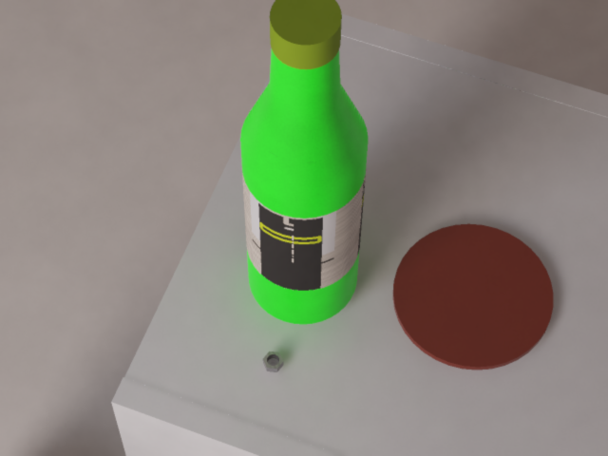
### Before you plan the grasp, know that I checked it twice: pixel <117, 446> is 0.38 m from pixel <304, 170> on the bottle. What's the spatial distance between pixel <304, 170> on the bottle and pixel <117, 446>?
0.38 m.

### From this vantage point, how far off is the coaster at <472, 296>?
0.659 m.

